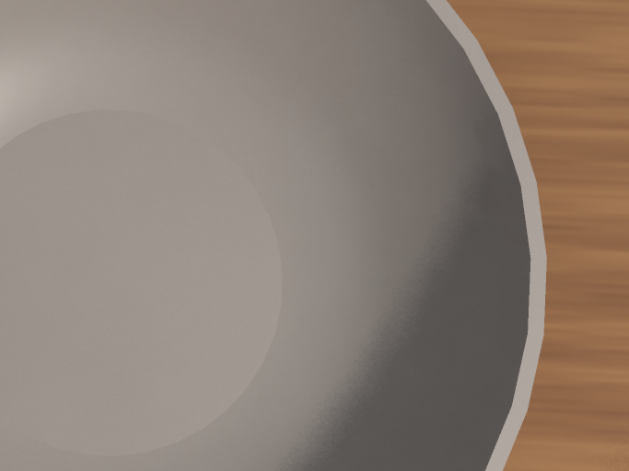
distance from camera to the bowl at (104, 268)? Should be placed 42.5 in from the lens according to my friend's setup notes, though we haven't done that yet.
37.3 in
